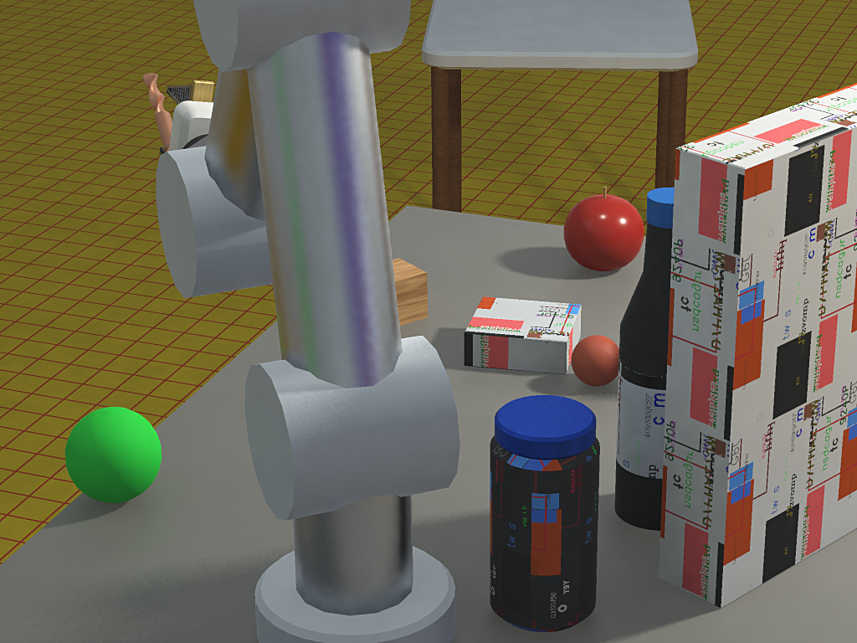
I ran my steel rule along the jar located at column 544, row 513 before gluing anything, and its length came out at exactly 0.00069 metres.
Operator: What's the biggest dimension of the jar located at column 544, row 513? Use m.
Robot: 0.00069 metres can't be right. It looks like about 0.15 metres.
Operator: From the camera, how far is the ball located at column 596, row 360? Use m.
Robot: About 1.58 metres
